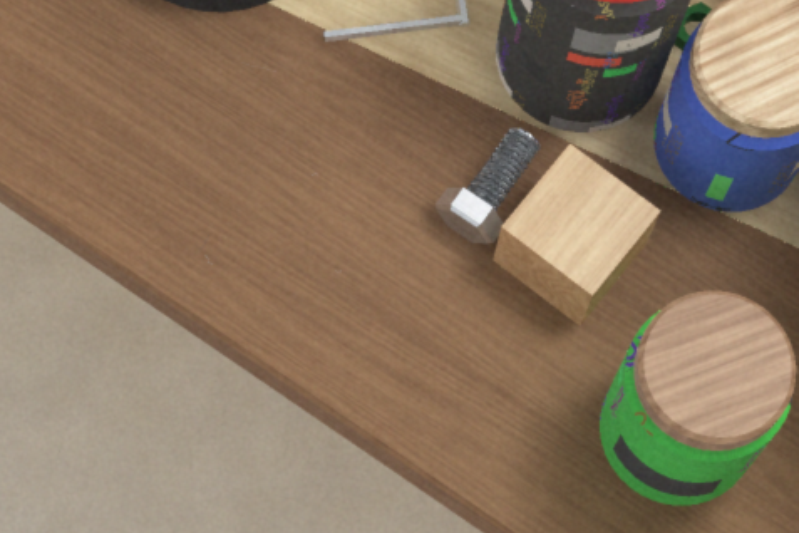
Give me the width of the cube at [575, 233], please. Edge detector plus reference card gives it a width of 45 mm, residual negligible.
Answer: 45 mm.
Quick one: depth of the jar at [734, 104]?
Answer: Around 856 mm.
